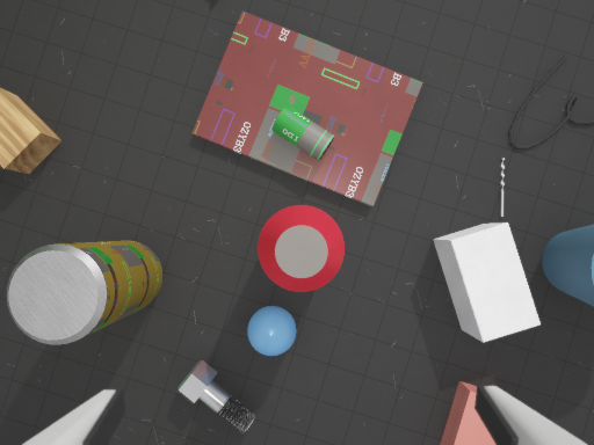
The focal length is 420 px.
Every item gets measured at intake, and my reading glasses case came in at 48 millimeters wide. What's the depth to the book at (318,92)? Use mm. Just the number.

388

